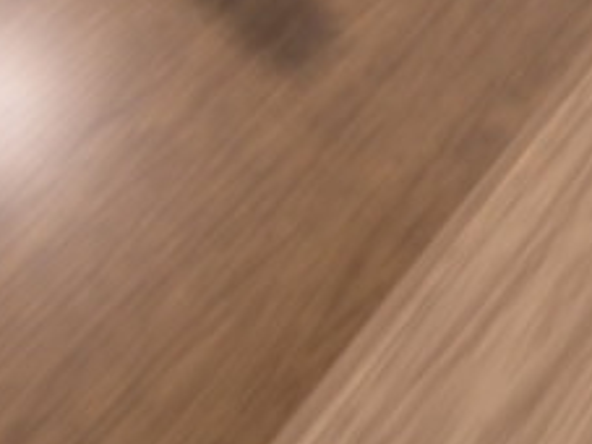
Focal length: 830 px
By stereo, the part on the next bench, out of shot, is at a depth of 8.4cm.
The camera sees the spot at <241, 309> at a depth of 110cm.
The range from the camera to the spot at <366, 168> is 124.1cm.
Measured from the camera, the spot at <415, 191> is 125.7cm away.
